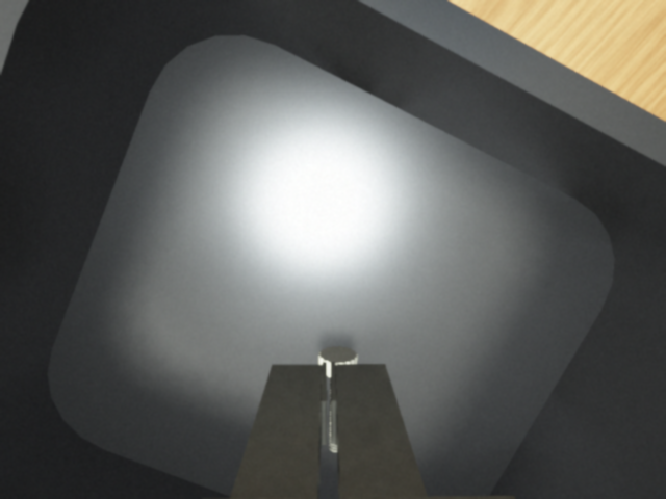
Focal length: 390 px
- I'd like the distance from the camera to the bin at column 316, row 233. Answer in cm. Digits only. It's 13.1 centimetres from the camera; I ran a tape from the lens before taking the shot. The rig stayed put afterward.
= 13.1
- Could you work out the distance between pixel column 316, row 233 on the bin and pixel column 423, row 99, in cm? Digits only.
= 5.3
